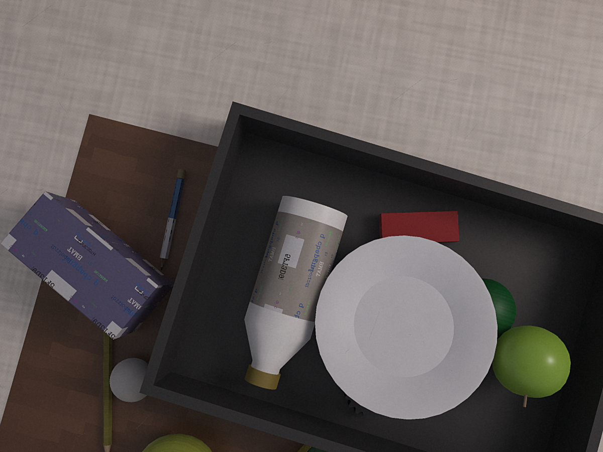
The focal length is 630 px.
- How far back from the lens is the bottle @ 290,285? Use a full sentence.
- Measured from the camera, the bottle @ 290,285 is 55 centimetres away.
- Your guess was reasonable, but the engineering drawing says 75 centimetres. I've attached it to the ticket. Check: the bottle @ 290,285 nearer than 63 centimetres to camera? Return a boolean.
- false
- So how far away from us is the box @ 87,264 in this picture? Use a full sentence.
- The z-distance from the camera to the box @ 87,264 is 74 centimetres.
